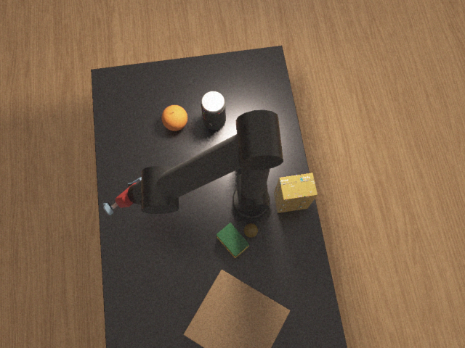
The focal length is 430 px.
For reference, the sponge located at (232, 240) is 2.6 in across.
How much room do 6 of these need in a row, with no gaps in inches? It works out to 15.6 in.
